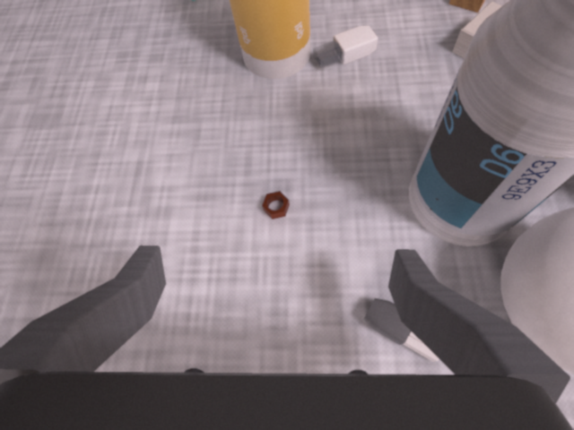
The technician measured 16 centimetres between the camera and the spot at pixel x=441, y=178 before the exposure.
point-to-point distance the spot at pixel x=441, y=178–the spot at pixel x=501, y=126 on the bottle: 4.4 centimetres
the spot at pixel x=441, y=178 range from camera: 16 centimetres
